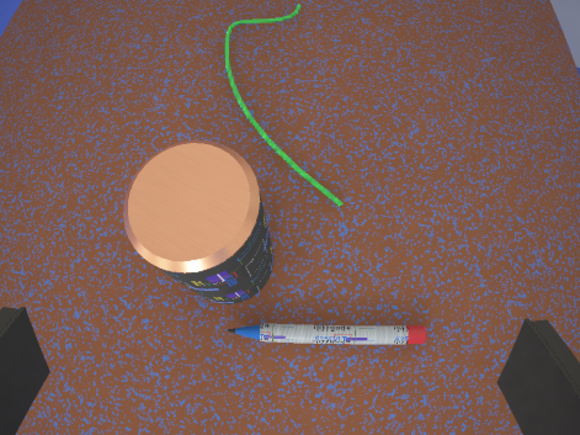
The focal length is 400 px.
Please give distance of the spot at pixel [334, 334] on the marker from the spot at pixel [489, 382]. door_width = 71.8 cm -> Close to 12.7 cm.
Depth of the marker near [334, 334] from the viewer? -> Roughly 26.2 cm from the viewpoint.
